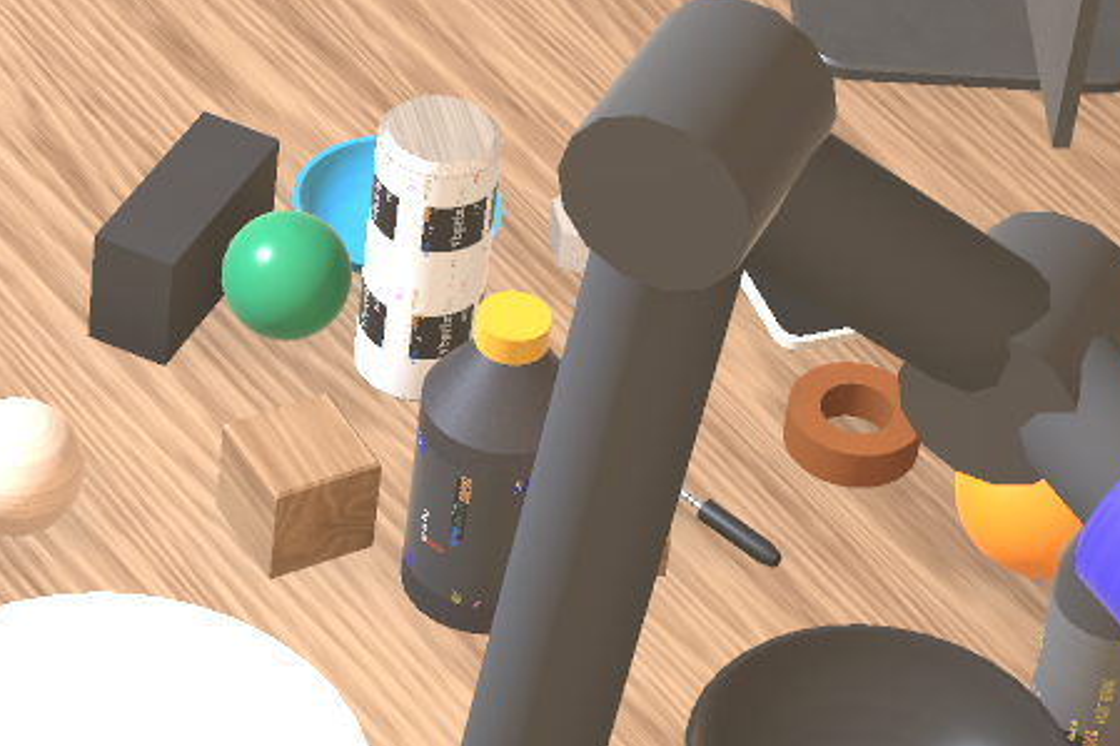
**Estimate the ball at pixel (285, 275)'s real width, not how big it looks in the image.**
0.05 m

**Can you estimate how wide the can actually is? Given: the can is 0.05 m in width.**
0.05 m

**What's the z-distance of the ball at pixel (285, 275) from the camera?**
2.19 m

